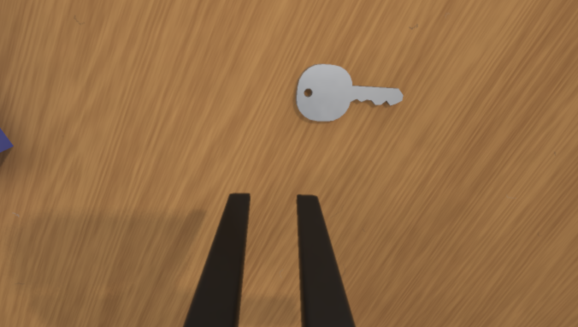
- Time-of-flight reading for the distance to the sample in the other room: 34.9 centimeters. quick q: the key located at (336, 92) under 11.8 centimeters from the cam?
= No
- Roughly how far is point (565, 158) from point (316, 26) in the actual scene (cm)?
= 16.3
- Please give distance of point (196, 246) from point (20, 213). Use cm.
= 8.6
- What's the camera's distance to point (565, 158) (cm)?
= 18.3
